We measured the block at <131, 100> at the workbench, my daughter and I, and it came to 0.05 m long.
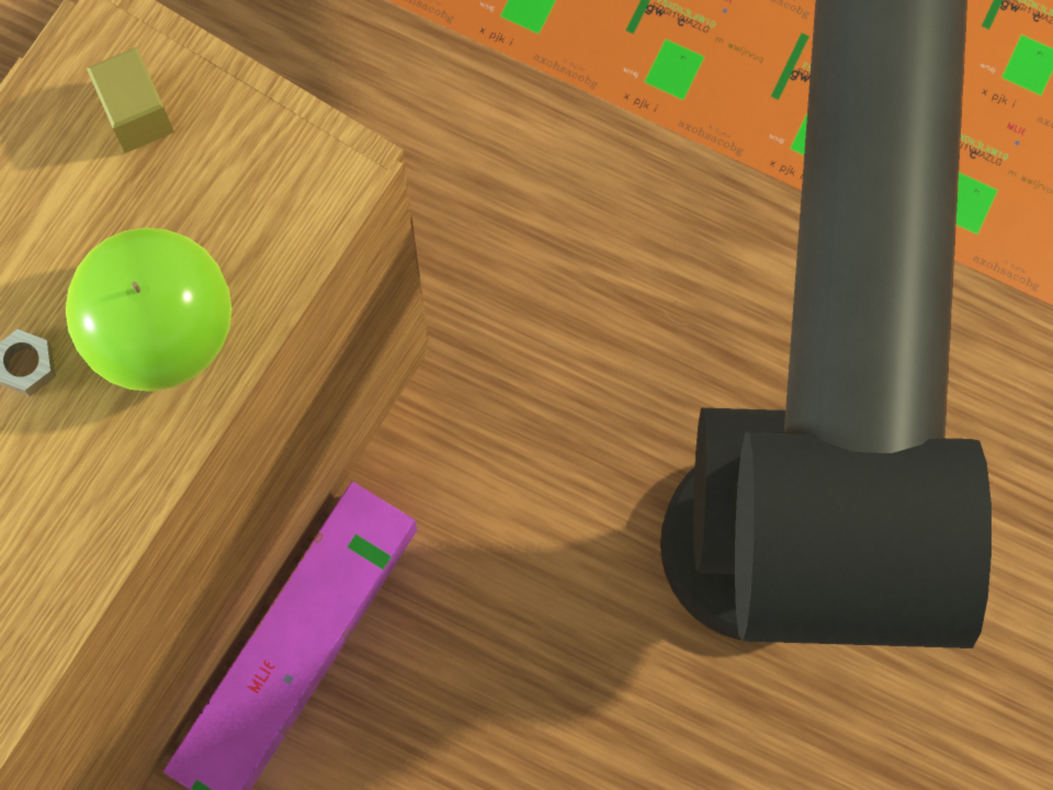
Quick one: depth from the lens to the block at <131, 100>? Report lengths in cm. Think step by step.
Actual size ≈ 5.0 cm (your figure)
Opposite edges: (112, 57), (148, 142)
Size in pixels = sqrt((148 - 112)^2 + (142 - 57)^2) = 92 px
Focal length ≈ 2480 px
Distance = focal length * actual size / size in pixels = 2480 * 5.0 / 92 = 134.8 cm
